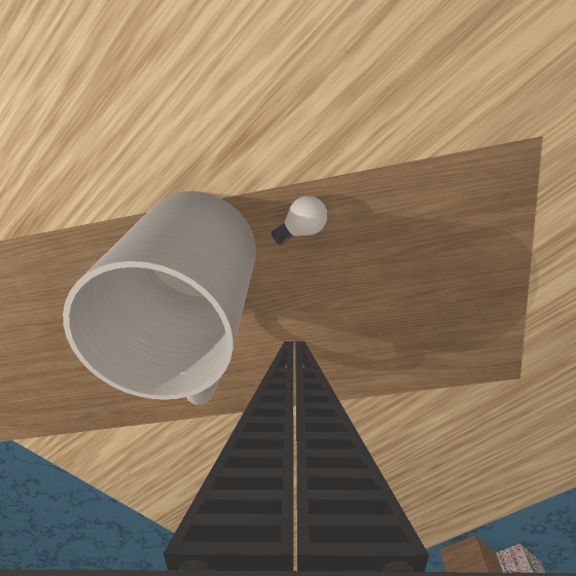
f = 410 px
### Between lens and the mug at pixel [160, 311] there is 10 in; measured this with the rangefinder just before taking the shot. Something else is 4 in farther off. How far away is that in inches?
14 in

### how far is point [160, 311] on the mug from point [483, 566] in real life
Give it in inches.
74.8 in

